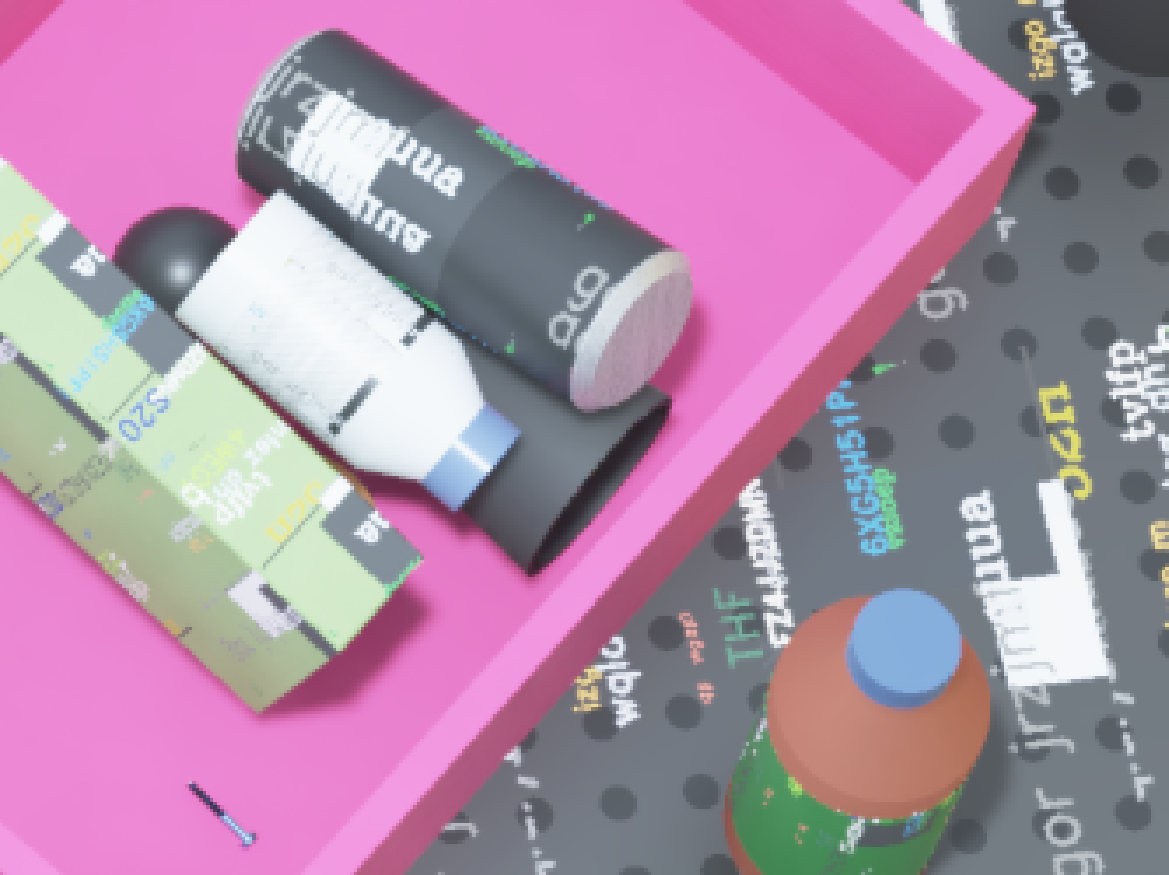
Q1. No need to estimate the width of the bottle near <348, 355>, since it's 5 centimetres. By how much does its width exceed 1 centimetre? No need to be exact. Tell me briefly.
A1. It works out to 4 centimetres.

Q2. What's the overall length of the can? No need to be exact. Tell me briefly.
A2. It's 16 centimetres long.

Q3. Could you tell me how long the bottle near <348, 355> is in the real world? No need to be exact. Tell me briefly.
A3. 11 centimetres end to end.

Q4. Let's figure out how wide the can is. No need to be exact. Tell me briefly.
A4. 6 centimetres wide.

